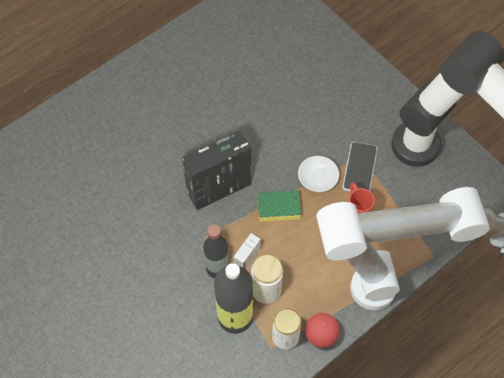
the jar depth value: 202cm
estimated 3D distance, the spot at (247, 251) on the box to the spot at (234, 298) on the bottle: 25cm
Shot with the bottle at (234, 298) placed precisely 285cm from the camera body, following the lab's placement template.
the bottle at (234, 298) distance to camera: 285cm
